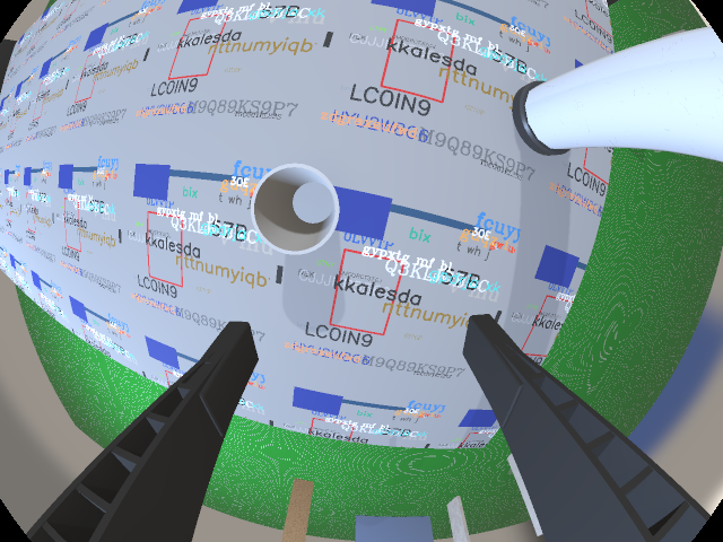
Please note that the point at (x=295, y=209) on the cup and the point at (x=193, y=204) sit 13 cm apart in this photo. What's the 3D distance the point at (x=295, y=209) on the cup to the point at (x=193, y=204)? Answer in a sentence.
The answer is 13 cm.
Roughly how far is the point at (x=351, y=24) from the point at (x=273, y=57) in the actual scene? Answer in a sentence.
It comes to 9.1 cm.
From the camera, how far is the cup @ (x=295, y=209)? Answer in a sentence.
That's 26.1 cm.
